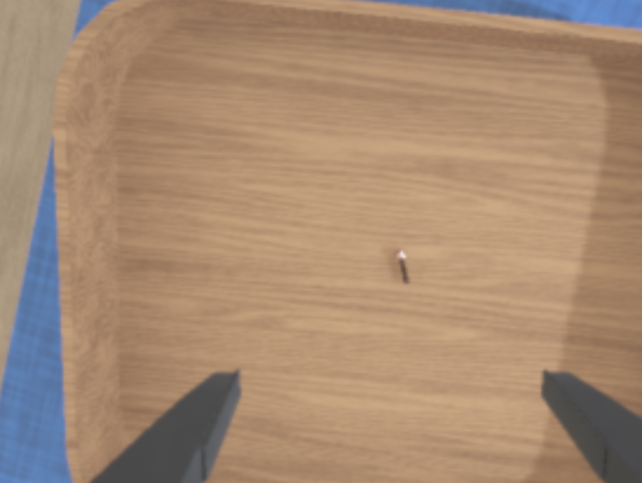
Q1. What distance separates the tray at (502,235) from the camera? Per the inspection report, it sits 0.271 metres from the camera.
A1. 0.271 metres.

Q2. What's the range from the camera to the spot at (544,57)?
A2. Around 0.251 metres.

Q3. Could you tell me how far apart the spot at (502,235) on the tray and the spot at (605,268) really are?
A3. Around 0.057 metres.

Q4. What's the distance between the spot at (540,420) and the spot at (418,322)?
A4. Around 0.09 metres.

